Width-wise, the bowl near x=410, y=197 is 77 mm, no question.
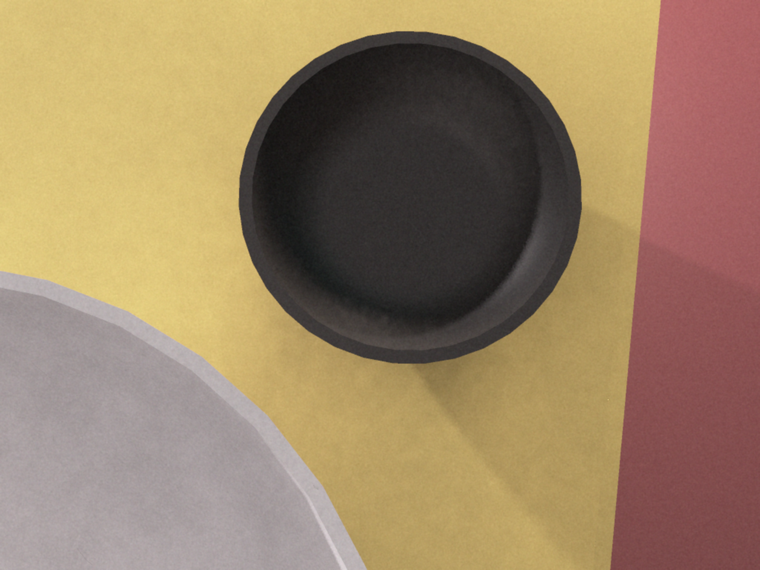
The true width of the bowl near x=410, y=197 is 77 mm.
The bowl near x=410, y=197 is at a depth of 251 mm.
